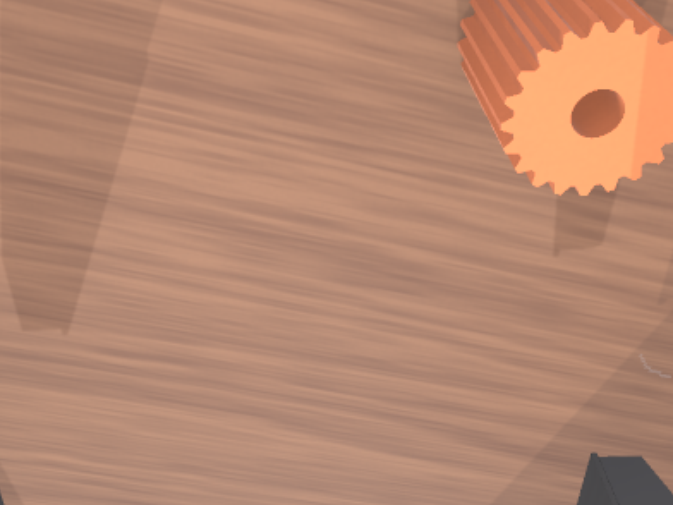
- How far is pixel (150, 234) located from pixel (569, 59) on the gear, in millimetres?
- 67 mm
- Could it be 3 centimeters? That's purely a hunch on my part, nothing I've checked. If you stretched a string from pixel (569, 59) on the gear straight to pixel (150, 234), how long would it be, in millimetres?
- 67 mm
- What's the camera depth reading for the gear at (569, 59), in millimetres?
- 87 mm
